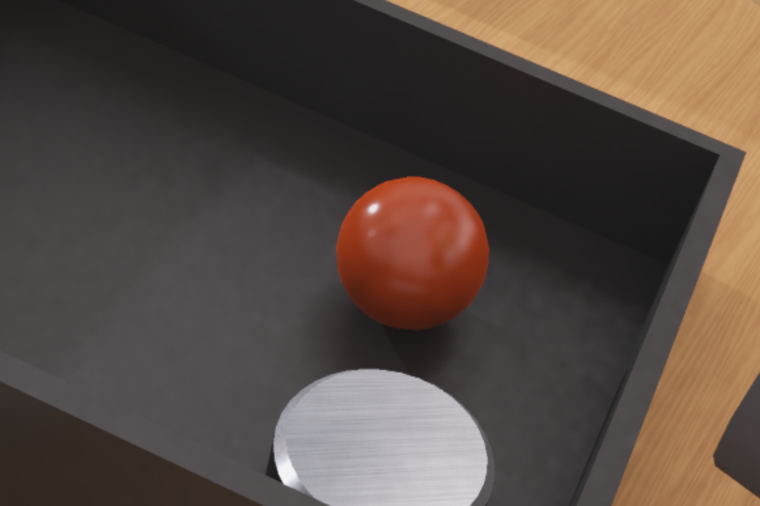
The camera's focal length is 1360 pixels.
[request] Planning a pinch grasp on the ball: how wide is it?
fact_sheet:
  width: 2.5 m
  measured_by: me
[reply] Roughly 2.5 inches. The 2.5 m figure must have the wrong number or unit.
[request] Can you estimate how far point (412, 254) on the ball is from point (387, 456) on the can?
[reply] 3.7 inches
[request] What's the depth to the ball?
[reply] 22.1 inches
